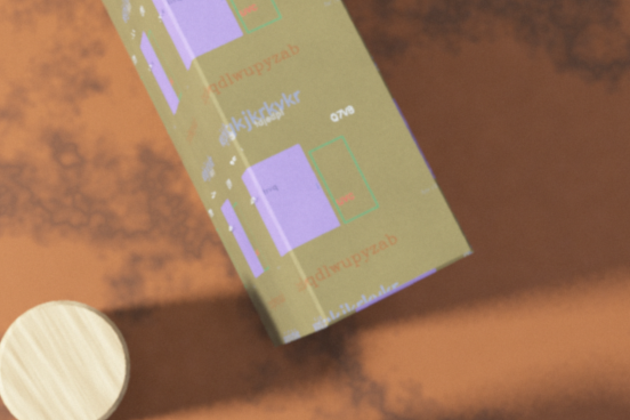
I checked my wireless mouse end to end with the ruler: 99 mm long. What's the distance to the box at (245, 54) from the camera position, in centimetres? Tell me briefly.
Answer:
Depth: 35 centimetres.
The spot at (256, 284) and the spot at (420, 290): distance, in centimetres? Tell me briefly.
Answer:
About 5.8 centimetres, straight-line.
